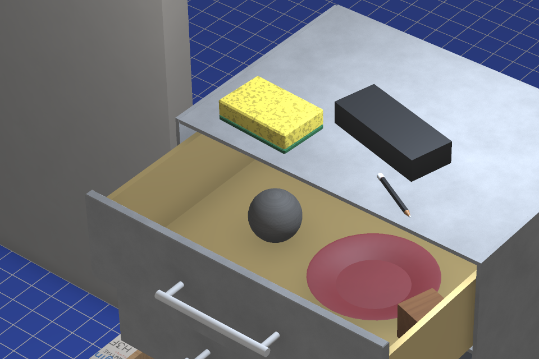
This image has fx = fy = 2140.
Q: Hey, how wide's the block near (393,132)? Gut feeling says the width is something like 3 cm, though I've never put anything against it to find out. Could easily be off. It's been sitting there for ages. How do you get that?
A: Depth ≈ 254.7 cm
Endpoints: (375, 154), (409, 110)
Apparent span = √((409 - 375)² + (154 - 110)²) = 56 px
Actual span = depth × apparent span / focal length = 254.7 × 56 / 2140 = 6.7 cm
